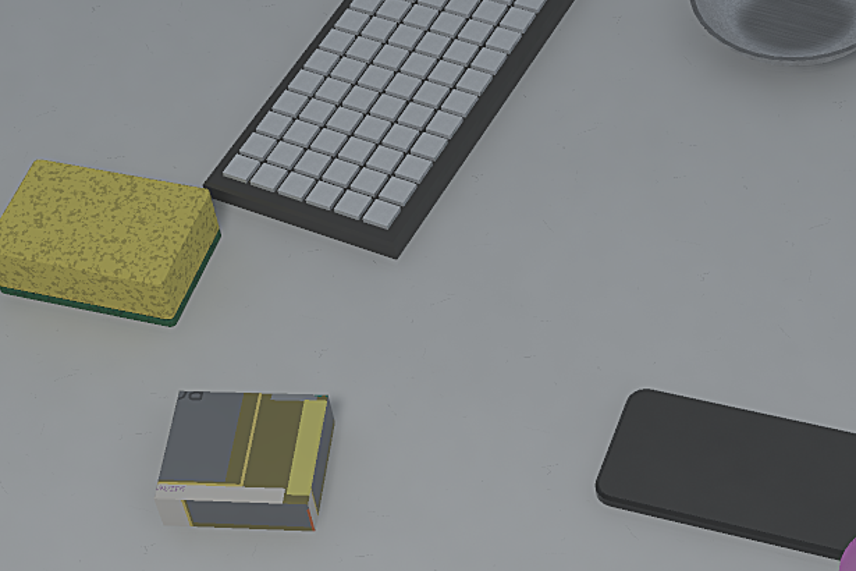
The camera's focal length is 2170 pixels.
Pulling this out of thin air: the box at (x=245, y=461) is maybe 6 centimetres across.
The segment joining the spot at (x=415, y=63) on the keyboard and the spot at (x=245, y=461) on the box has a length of 31 centimetres.
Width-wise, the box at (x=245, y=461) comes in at 9 centimetres.
